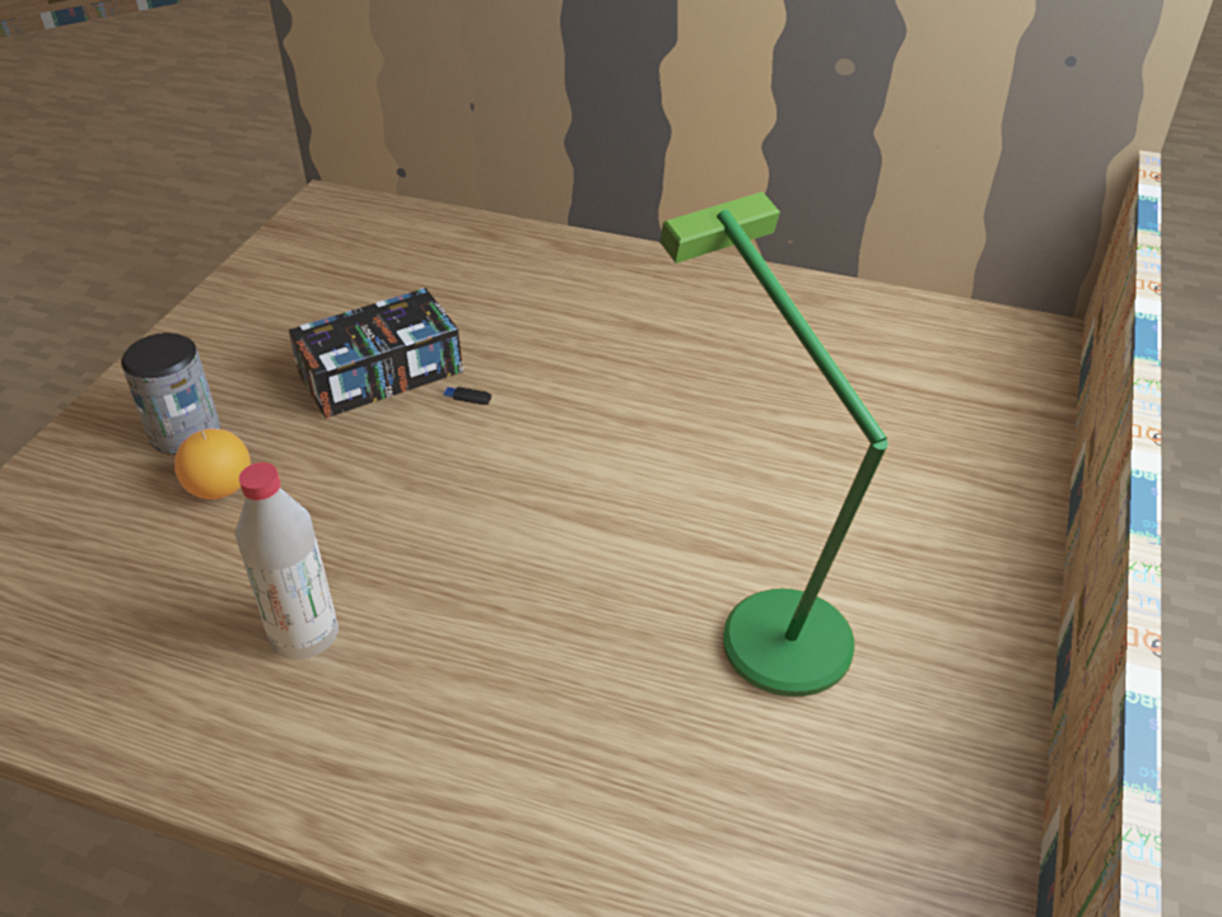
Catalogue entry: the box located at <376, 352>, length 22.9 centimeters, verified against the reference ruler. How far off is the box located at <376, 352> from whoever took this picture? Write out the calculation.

True size ~ 22.9 cm (given)
Opposite edges: (300, 375), (457, 328)
Apparent size = sqrt((457 - 300)**2 + (375 - 328)**2) = 164 px
Focal length ~ 1160 px
Distance = focal length * true size / apparent size = 1160 * 22.9 / 164 = 162.0 cm
